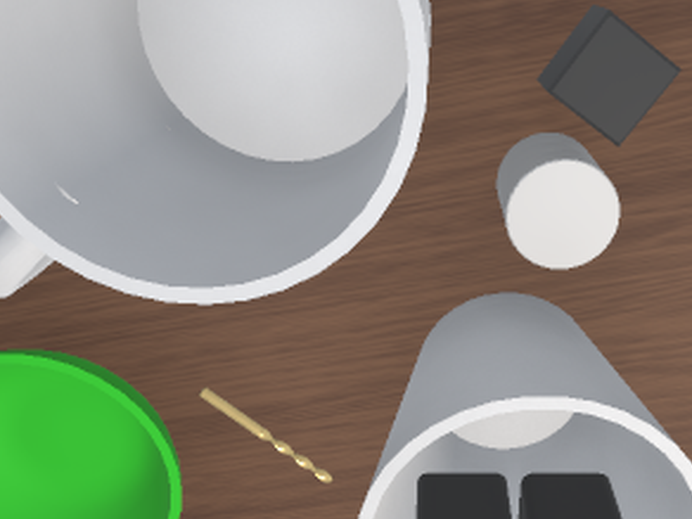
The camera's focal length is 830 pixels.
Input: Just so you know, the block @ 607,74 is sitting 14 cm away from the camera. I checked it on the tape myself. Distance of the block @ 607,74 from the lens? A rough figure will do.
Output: 14 cm
